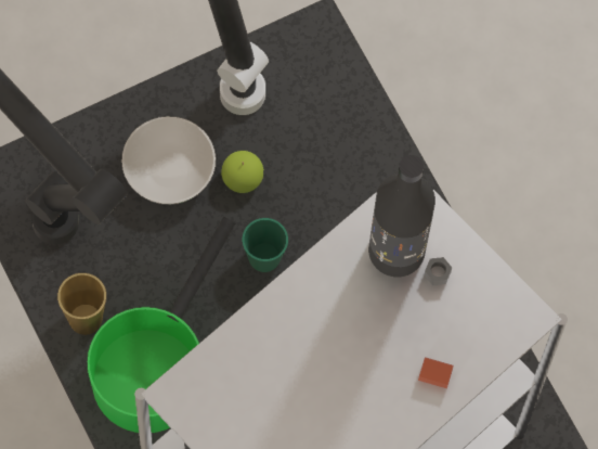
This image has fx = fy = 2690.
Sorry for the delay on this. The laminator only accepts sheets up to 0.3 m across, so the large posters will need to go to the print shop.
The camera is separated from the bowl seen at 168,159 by 4.2 m.
